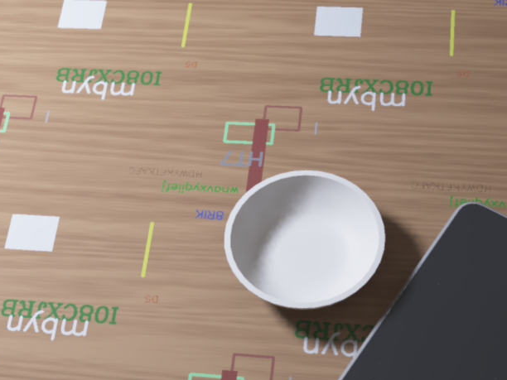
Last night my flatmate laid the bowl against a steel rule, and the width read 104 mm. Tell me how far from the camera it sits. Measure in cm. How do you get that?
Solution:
Actual size ≈ 10.4 cm (from the question)
Endpoints: (224, 240), (383, 240)
Apparent size = 383 − 224 = 159 px
Focal length ≈ 1200 px
Depth = focal length × actual size / apparent size = 1200 × 10.4 / 159 = 78.5 cm
